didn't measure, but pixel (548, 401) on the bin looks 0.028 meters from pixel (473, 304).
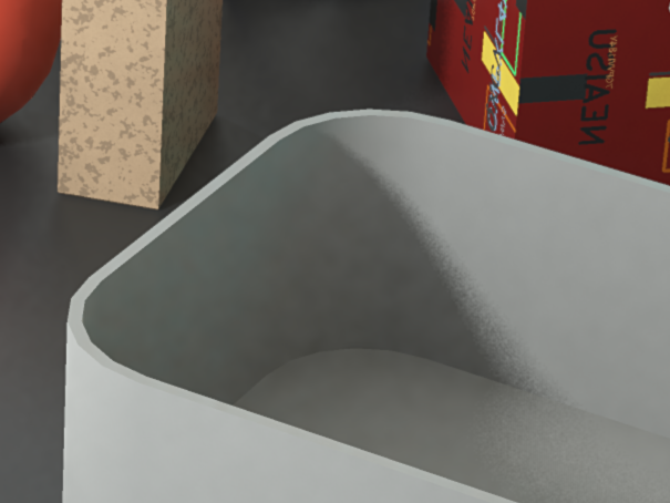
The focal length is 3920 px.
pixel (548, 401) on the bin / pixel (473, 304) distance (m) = 0.034
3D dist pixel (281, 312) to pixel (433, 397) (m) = 0.048
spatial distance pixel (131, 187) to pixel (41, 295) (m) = 0.06
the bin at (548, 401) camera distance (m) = 1.079
